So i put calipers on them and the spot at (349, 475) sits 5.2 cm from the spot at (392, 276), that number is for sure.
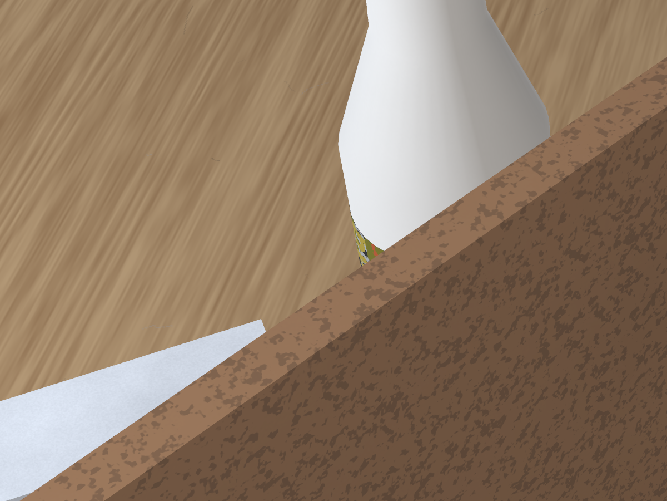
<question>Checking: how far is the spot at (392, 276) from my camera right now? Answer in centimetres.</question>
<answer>41.6 cm</answer>
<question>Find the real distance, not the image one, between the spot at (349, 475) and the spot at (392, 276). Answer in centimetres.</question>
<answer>5.2 cm</answer>
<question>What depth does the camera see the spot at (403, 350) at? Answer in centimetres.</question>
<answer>42.4 cm</answer>
